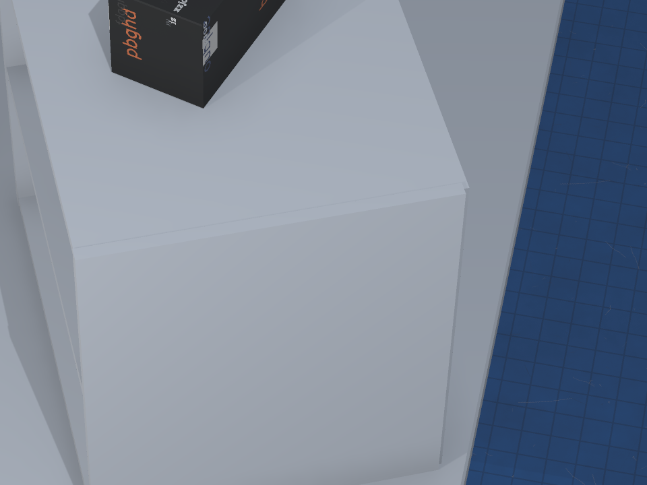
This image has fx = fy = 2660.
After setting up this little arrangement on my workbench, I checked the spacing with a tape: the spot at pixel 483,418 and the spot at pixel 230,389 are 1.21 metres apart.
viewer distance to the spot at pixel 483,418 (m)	3.2
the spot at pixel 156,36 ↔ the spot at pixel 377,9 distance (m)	0.2
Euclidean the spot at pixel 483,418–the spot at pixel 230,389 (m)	1.21
